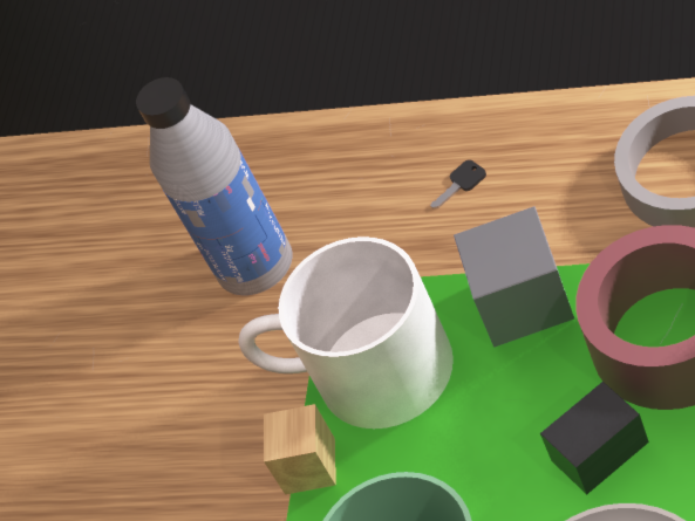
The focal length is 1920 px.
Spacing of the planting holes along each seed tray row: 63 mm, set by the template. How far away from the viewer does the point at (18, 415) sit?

~1293 mm

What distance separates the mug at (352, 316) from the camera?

~1240 mm

